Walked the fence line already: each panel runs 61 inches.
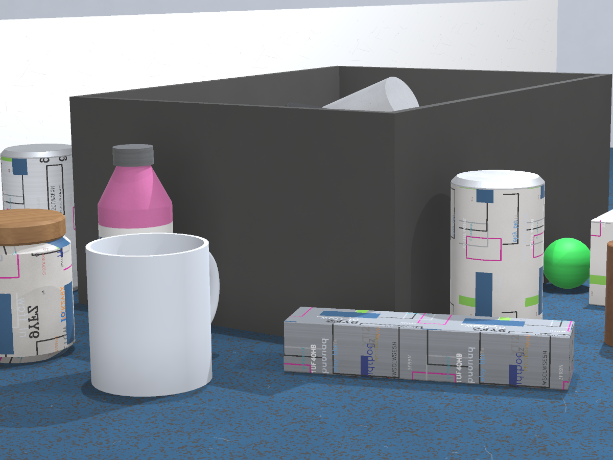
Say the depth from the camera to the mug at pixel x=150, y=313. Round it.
That's 34 inches.

